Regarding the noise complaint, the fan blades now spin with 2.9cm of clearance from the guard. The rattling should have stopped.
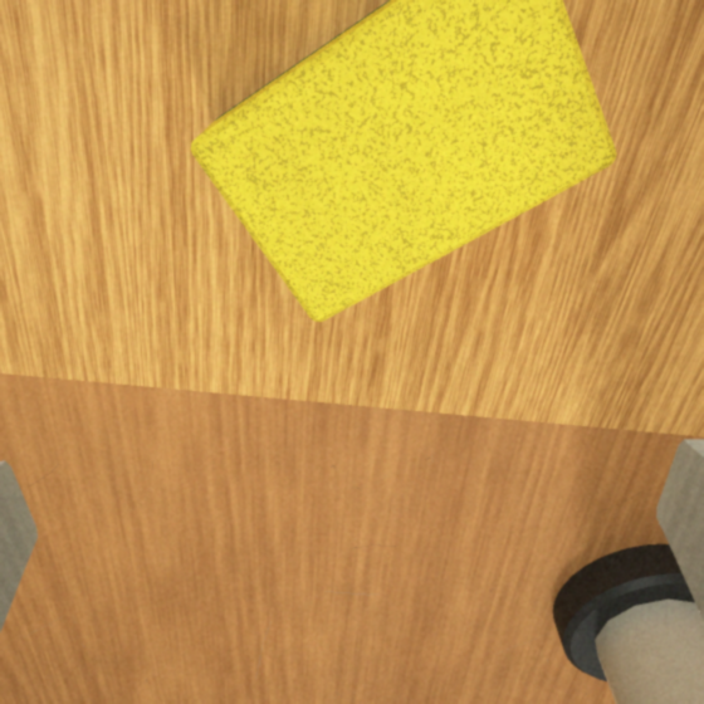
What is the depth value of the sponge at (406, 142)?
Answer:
Approx. 15.8cm
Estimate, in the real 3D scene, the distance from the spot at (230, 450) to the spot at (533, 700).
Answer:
Approx. 26cm
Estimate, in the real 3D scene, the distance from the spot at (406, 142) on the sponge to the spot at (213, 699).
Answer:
Approx. 34.9cm
